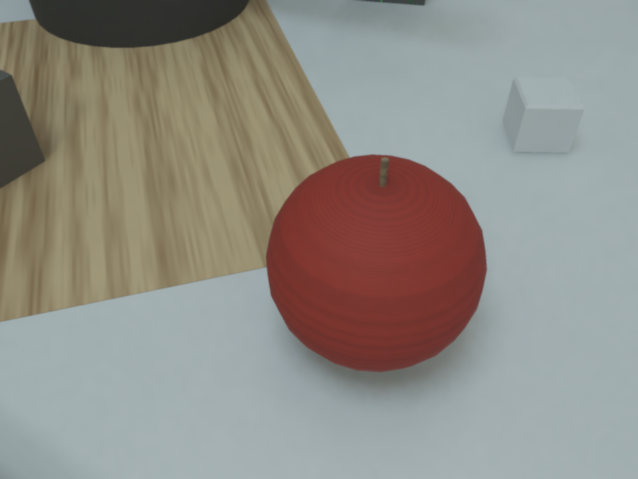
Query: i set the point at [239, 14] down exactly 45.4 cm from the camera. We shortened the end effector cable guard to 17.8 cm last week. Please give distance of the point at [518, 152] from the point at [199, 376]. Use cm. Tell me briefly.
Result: I get 21.2 centimetres.
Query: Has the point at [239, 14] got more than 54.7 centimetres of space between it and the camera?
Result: nope
